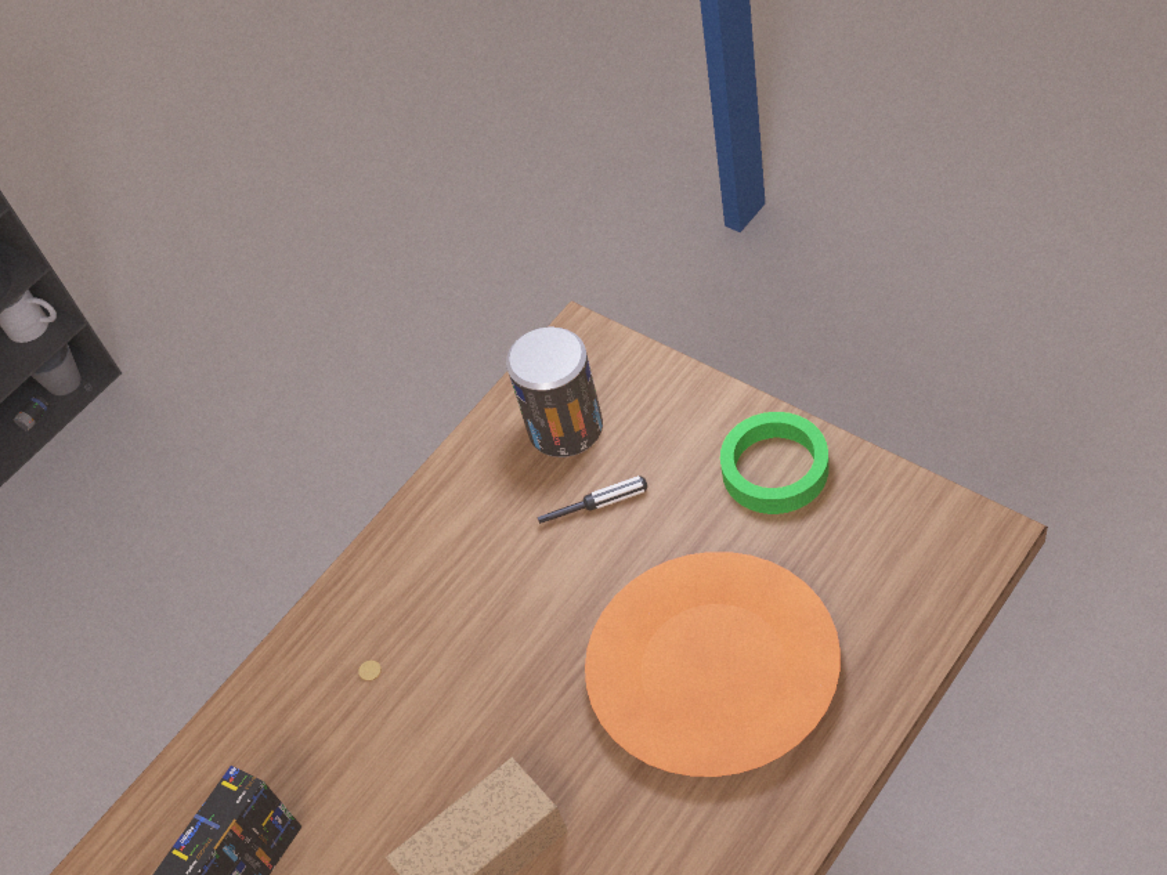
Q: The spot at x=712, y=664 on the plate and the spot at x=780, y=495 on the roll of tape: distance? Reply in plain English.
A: That's roughly 176mm.
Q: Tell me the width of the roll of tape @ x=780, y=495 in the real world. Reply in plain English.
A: Probably around 99mm.
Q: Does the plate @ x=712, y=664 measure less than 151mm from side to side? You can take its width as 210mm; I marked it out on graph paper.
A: No
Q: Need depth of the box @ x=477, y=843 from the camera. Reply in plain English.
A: The depth is 1116mm.
